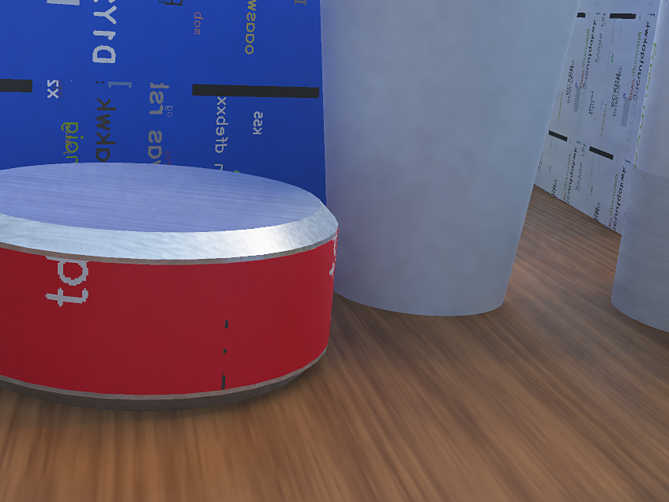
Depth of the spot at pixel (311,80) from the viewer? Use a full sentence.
Along the camera's viewing axis, the spot at pixel (311,80) is 33.1 centimetres out.
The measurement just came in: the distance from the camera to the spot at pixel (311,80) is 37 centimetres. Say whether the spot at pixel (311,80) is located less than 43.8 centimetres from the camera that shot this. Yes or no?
Yes
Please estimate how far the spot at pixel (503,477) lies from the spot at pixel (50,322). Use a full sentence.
The 3D distance between the spot at pixel (503,477) and the spot at pixel (50,322) comes to 9.5 centimetres.
